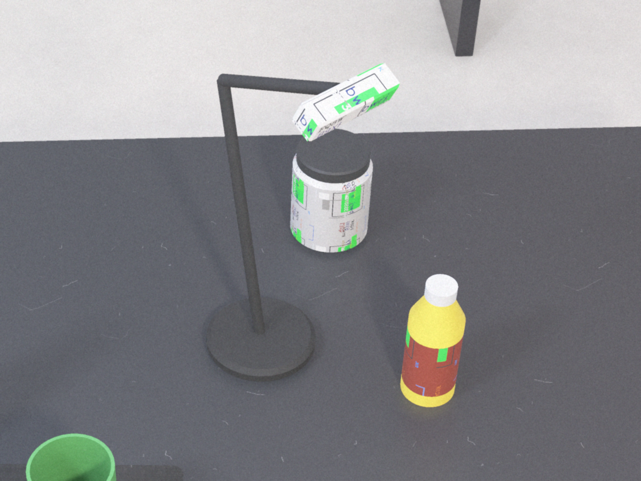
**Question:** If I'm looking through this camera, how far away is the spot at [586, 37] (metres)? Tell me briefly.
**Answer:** The depth of the spot at [586, 37] is 2.98 m.

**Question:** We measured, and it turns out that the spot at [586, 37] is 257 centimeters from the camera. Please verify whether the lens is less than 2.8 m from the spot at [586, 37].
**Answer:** yes

